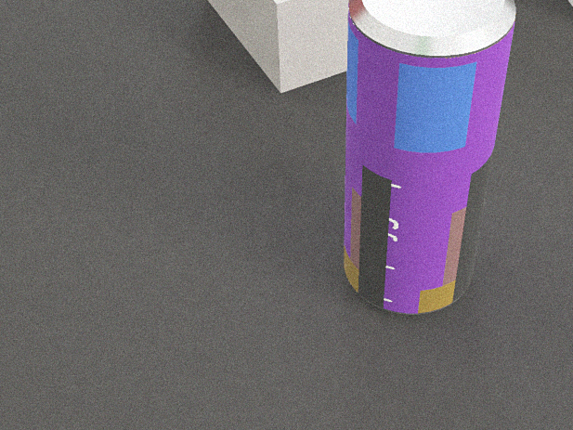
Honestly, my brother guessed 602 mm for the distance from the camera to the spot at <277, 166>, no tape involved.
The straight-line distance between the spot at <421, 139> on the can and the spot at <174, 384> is 134 mm.
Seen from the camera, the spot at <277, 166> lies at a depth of 446 mm.
